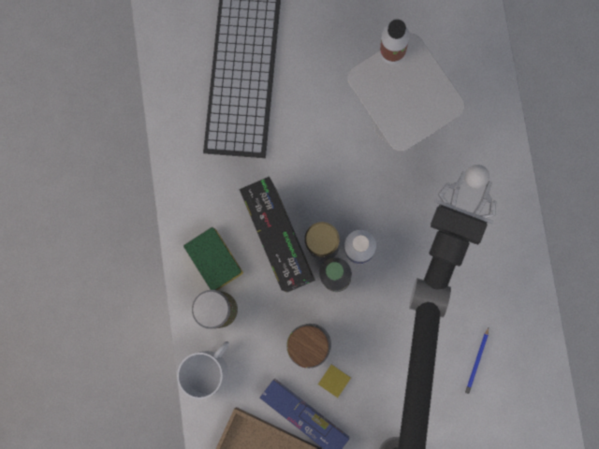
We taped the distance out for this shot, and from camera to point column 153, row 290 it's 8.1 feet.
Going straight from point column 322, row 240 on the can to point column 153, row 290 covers 3.8 feet.
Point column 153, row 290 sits 8.1 feet from the camera.
